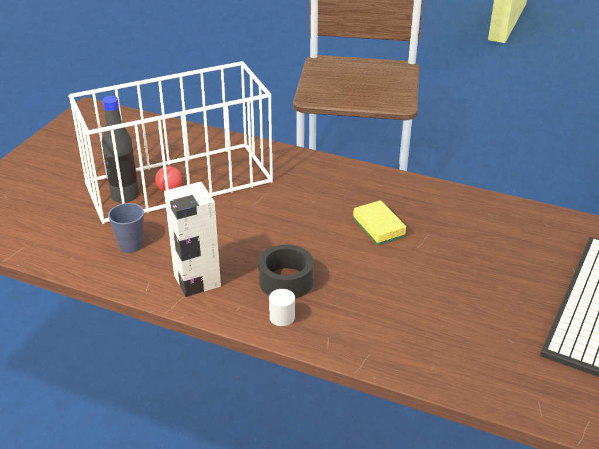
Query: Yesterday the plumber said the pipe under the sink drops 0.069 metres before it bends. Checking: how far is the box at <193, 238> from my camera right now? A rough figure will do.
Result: Roughly 1.4 metres.
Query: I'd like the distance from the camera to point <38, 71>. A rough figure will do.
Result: Point <38, 71> sits about 4.1 metres away.
